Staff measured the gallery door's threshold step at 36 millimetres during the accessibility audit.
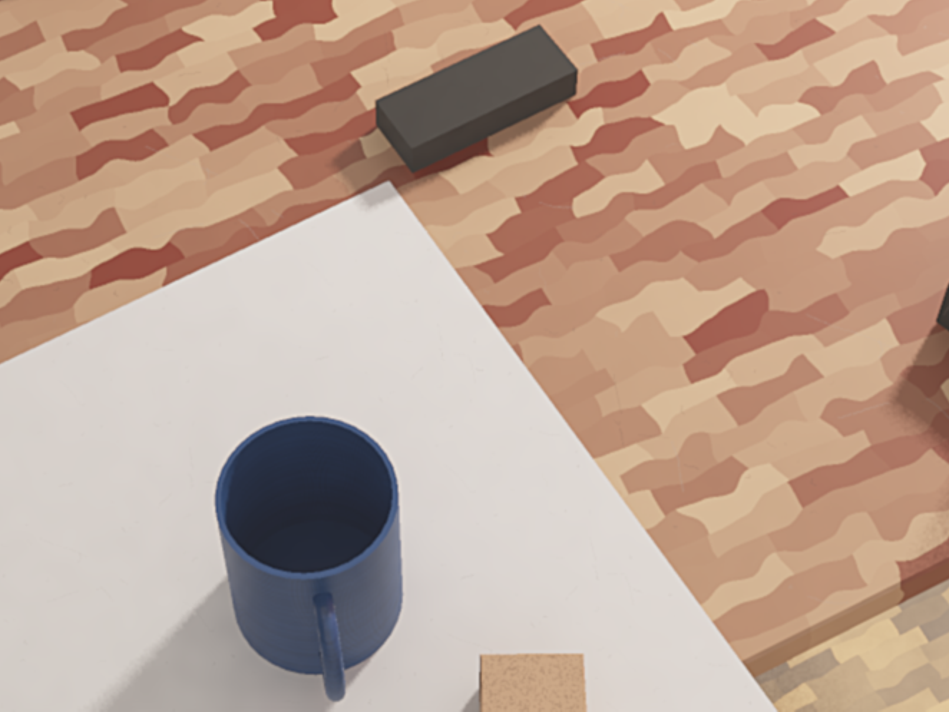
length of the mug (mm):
135
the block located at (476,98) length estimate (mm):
126
